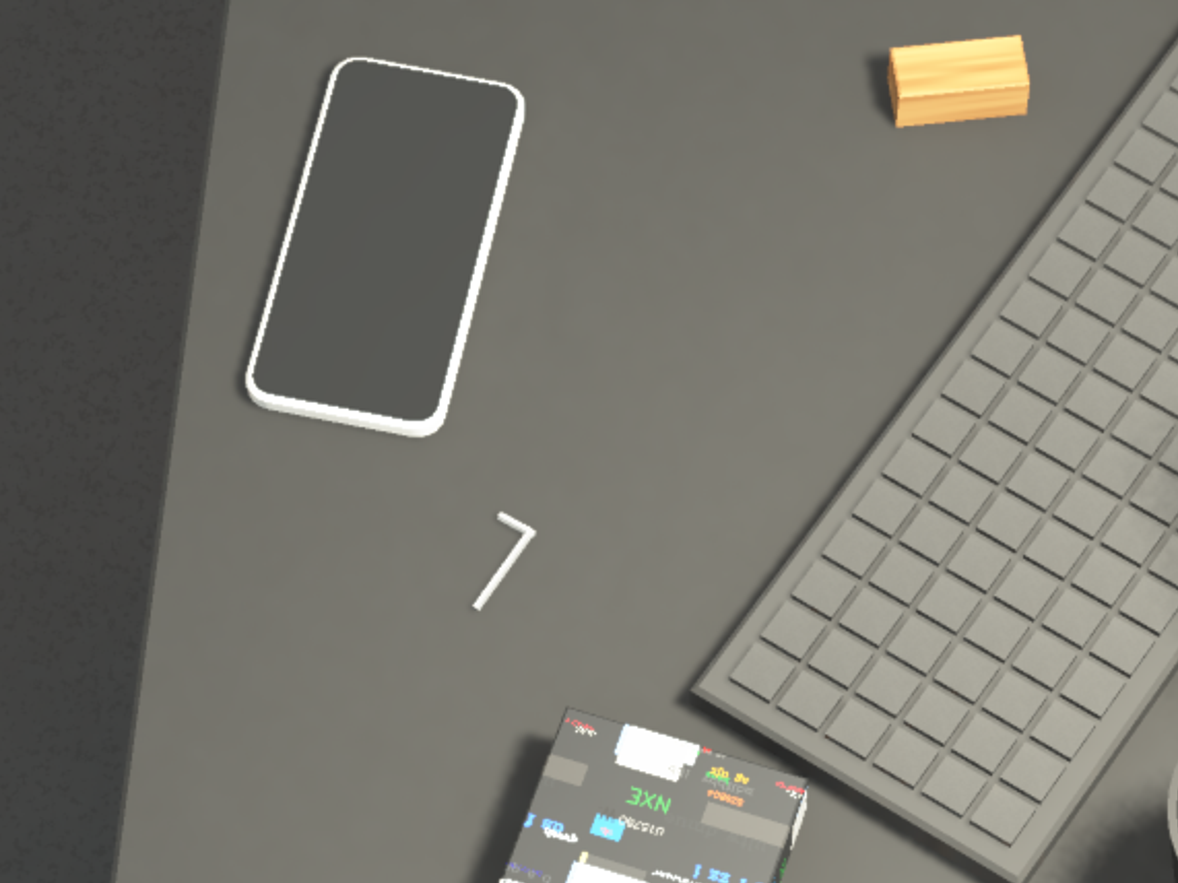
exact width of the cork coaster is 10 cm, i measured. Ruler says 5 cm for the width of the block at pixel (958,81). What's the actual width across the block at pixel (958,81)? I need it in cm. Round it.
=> 5
